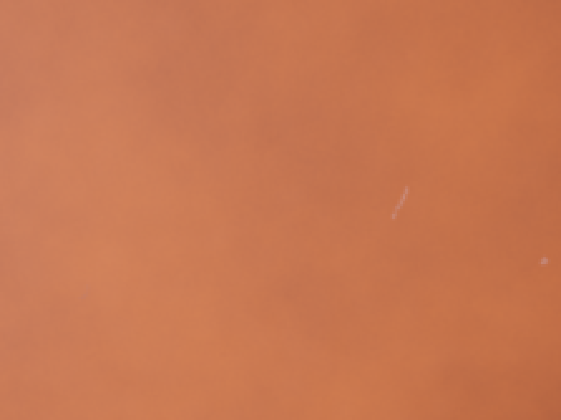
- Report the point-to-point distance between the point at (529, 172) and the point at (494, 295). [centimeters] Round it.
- 3 centimetres
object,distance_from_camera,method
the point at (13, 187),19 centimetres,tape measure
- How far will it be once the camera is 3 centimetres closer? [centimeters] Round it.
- 16 centimetres
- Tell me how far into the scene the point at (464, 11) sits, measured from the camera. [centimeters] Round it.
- 20 centimetres
